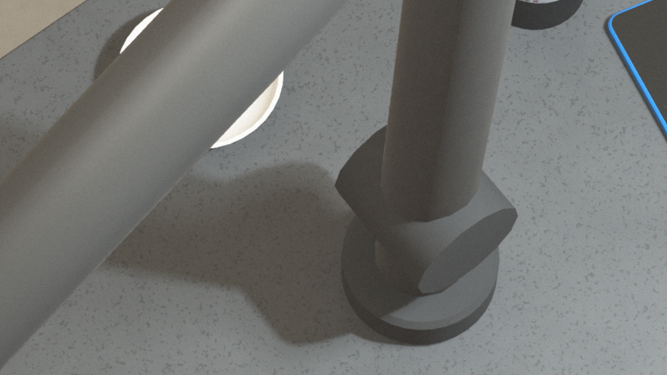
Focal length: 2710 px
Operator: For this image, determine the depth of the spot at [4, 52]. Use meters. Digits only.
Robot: 2.91
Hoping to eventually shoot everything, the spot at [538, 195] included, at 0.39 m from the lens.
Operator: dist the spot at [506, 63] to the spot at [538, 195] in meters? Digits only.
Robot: 0.1
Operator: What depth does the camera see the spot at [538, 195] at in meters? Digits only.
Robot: 1.86
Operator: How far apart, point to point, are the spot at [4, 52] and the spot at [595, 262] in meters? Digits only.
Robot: 1.21
